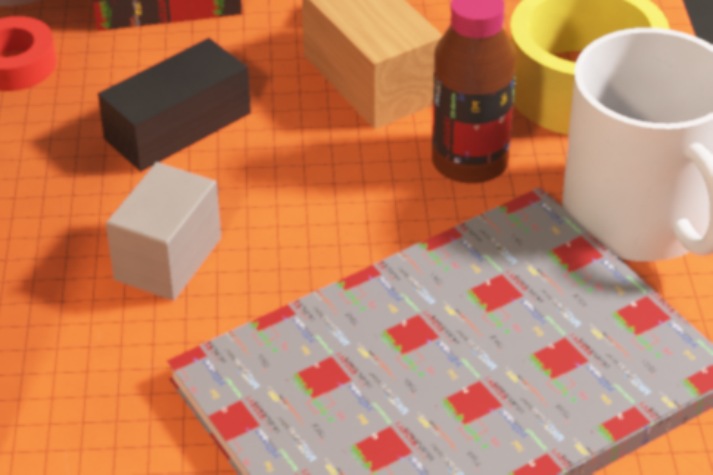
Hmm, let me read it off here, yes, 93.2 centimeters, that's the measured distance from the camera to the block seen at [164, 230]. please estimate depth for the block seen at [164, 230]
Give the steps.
Depth = 93.2 cm (given)
So the depth is 93.2 cm.
